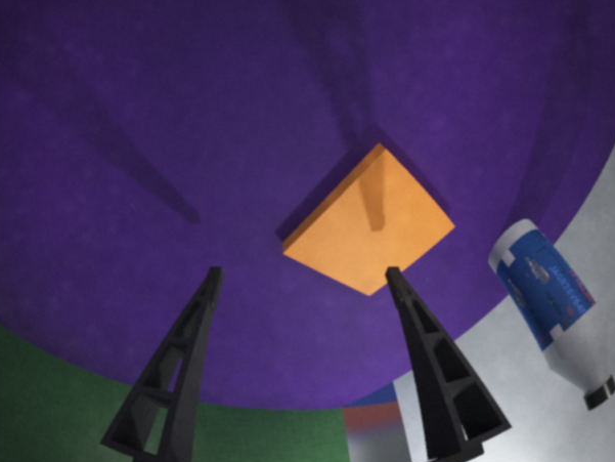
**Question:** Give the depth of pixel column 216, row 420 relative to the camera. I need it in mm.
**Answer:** 411

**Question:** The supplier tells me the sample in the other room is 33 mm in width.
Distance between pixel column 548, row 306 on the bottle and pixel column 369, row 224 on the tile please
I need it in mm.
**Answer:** 165

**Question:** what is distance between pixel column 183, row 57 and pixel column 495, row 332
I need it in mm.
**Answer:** 684

